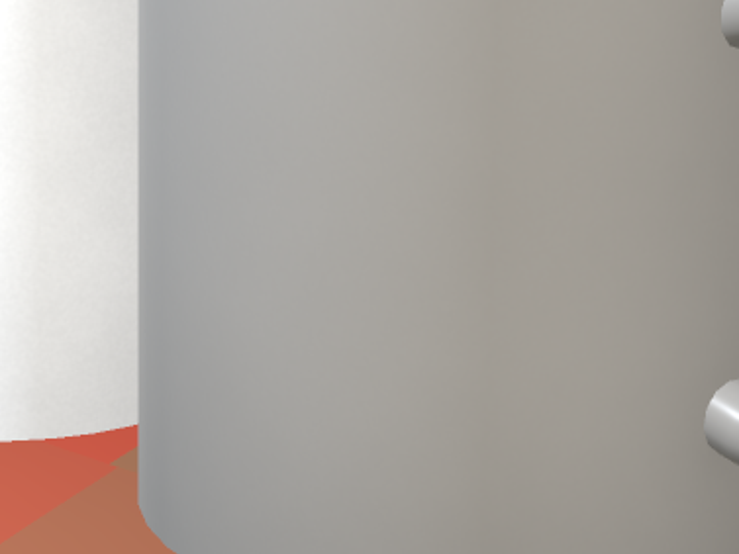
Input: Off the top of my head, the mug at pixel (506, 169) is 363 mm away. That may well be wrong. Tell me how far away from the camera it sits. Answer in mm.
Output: 639 mm
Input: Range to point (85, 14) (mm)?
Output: 701 mm
